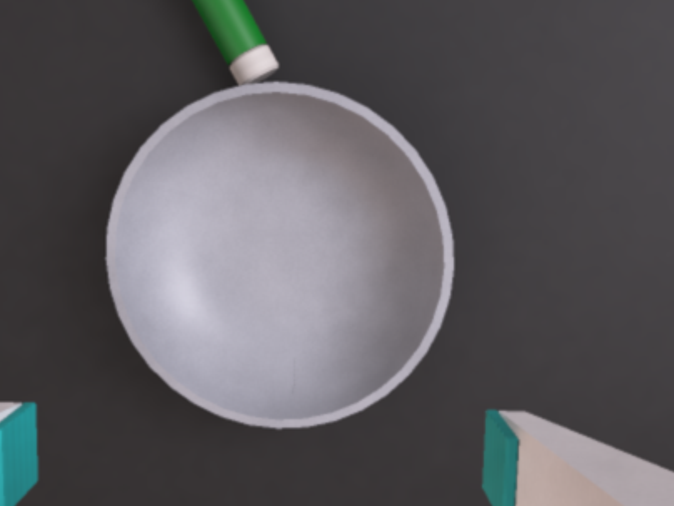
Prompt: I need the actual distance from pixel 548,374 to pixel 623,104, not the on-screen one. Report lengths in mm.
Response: 98 millimeters

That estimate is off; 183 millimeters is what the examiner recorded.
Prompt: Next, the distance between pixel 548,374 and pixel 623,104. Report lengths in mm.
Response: 183 millimeters

